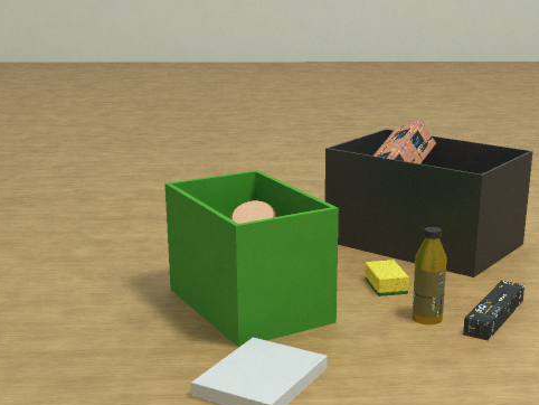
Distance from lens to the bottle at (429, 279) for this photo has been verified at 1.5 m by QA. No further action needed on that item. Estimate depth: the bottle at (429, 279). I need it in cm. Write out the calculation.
Distance from the camera ≈ 150.0 cm (as stated)
There's nothing to calculate: the depth is 150.0 cm.
